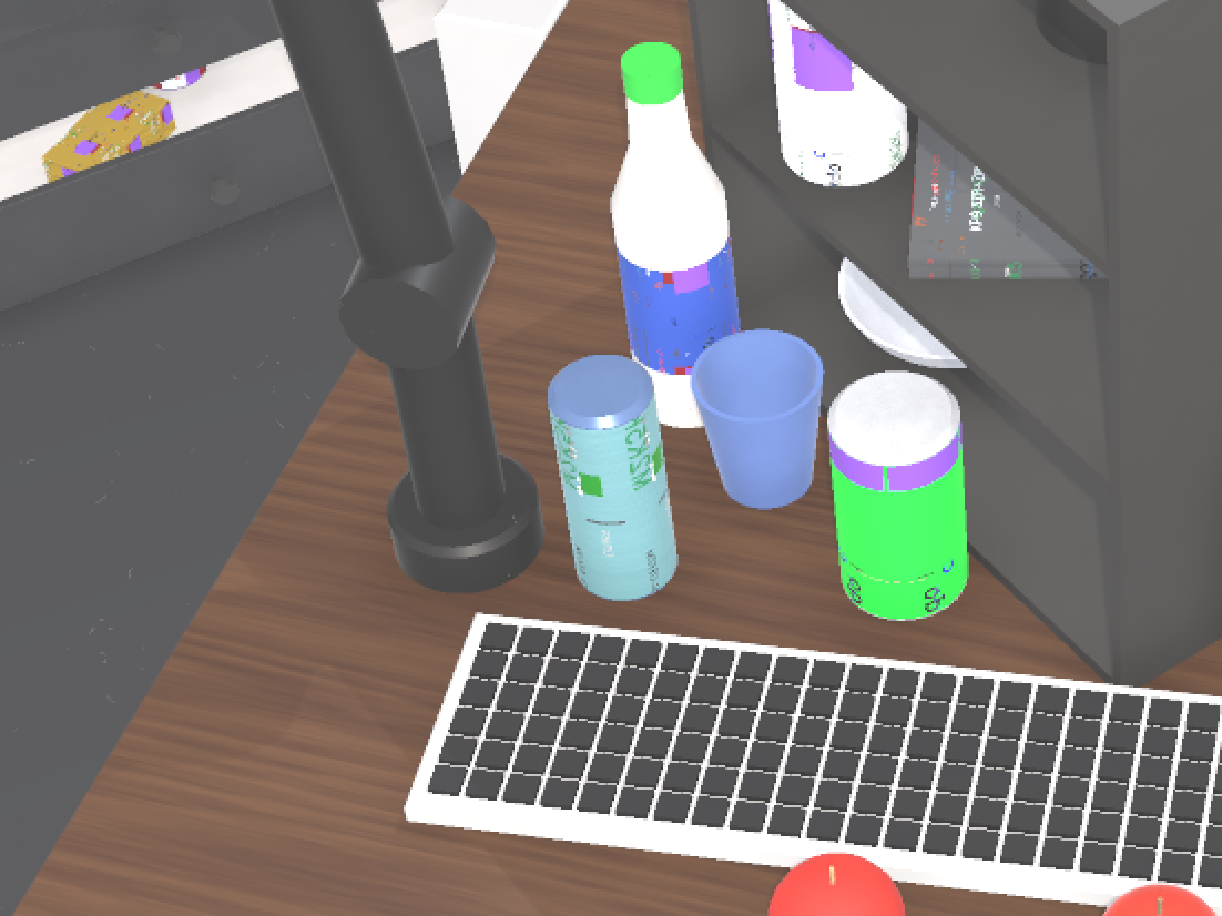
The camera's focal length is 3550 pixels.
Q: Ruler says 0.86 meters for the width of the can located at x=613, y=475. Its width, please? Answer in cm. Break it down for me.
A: 0.86 meters can't be right, so I'll go by the picture.
Distance ≈ 178.1 cm
Edge pixels: (562, 485), (663, 470)
Span in the image = √((663 - 562)² + (485 - 470)²) = 102 px
Actual span = distance × span in the image / focal length = 178.1 × 102 / 3550 = 5.1 cm
